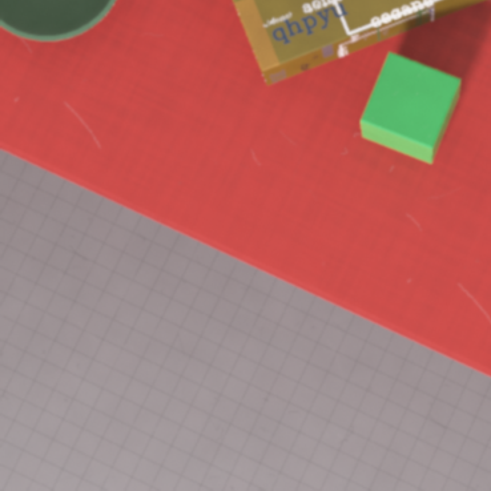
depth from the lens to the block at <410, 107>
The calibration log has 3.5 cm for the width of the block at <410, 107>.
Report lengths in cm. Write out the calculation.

Real size ≈ 3.5 cm (your figure)
Edges: (373, 92), (447, 122)
Apparent size = √((447 − 373)² + (122 − 92)²) = 80 px
Focal length ≈ 1580 px
Depth = focal length × real size / apparent size = 1580 × 3.5 / 80 = 69.1 cm
